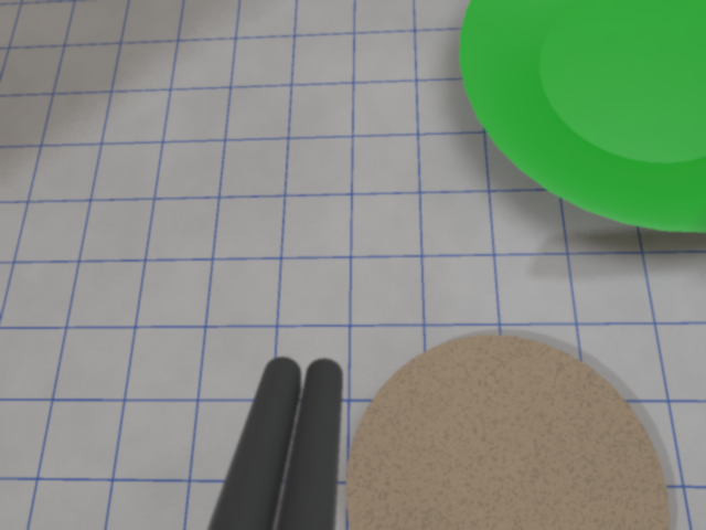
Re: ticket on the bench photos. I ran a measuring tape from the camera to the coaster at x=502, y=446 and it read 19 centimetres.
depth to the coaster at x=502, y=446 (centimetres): 19
